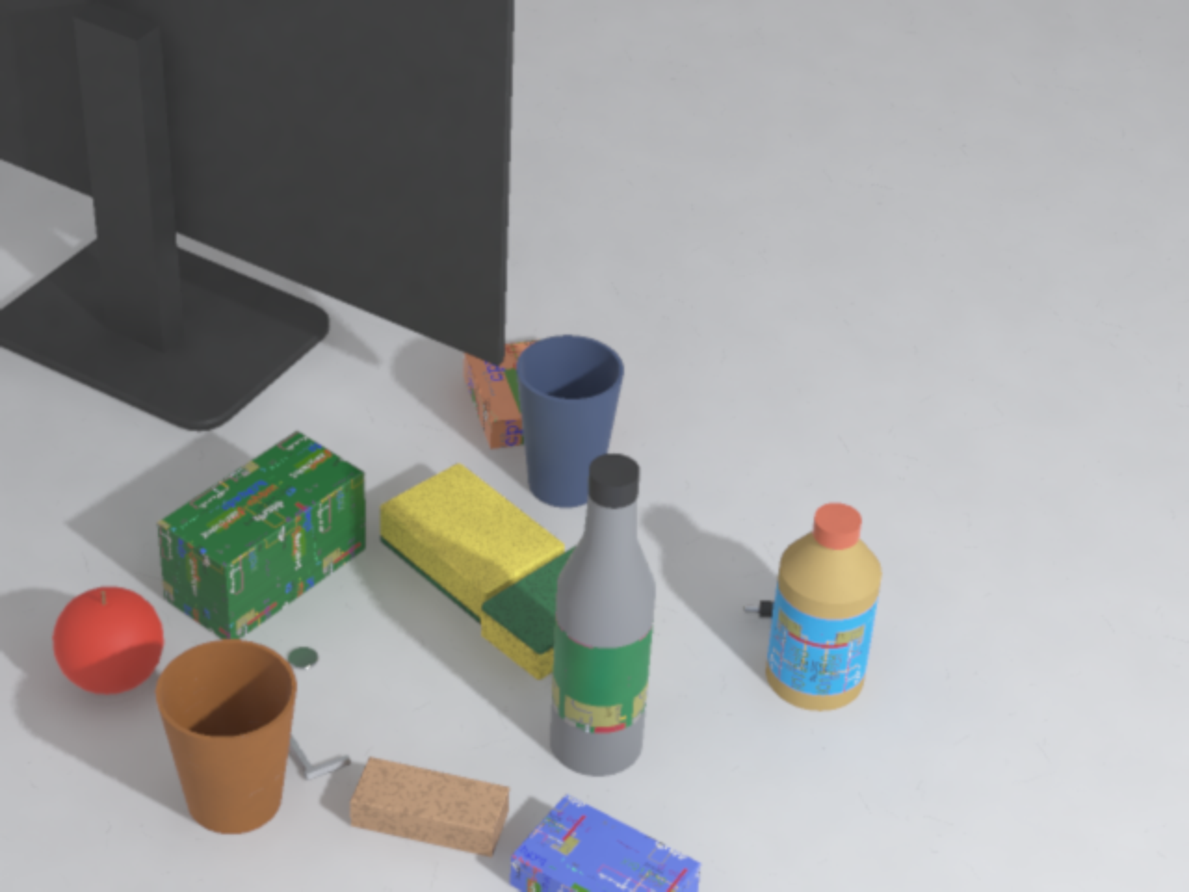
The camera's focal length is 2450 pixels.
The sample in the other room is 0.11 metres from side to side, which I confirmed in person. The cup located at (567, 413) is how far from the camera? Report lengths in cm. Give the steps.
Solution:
Physical size ≈ 6.3 cm
Edges: (522, 421), (614, 421)
Size in the image = 614 - 522 = 92 px
Depth = focal length × physical size / size in the image = 2450 × 6.3 / 92 = 167.8 cm
